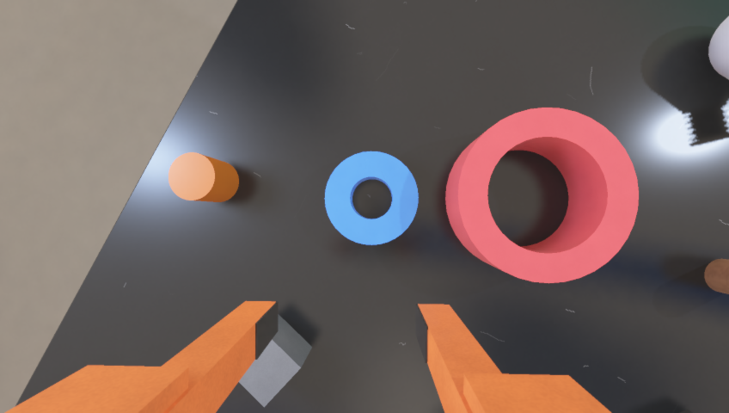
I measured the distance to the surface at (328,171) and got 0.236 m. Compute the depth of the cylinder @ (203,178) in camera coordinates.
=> 0.206 m
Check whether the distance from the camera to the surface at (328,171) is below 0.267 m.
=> yes
